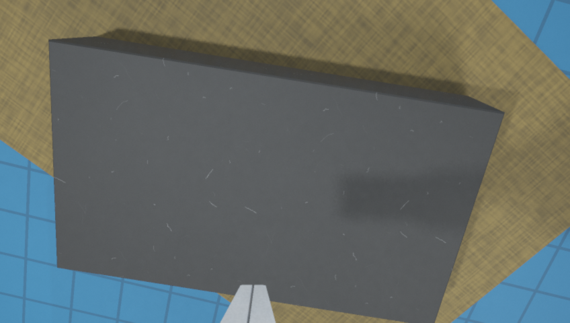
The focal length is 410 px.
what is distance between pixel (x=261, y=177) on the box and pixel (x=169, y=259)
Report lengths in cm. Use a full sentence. The vector from pixel (x=261, y=177) on the box to pixel (x=169, y=259) has a length of 7.3 cm.
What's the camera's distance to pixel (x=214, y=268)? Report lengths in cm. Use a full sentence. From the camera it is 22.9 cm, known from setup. Measured from the camera, pixel (x=214, y=268) is 22.9 cm away.
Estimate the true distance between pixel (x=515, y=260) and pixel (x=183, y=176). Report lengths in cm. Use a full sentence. Between pixel (x=515, y=260) and pixel (x=183, y=176), the distance is 22.4 cm.
